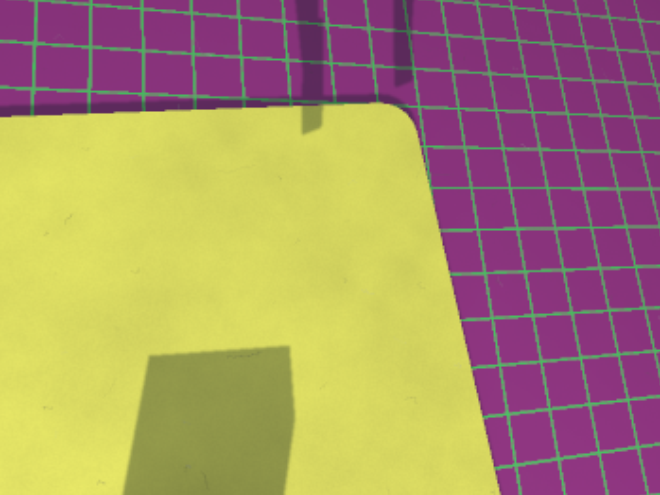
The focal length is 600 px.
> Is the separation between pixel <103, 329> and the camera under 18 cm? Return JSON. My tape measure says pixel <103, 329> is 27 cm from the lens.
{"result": false}
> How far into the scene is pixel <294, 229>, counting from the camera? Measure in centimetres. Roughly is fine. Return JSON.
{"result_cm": 30}
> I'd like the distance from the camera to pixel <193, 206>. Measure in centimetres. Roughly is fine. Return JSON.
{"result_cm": 29}
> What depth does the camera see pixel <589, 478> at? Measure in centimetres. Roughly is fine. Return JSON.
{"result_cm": 30}
